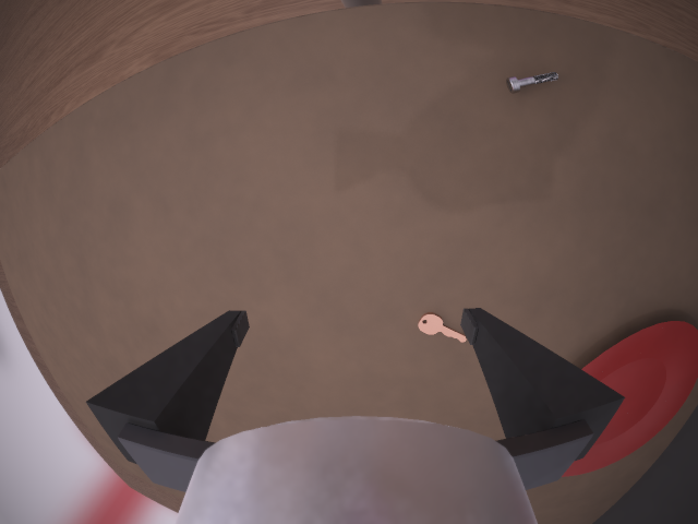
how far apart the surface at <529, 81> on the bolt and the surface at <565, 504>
65.1 cm
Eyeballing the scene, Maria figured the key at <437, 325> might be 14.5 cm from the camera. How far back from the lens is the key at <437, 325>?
24.4 cm
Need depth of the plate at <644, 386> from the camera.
22.7 cm
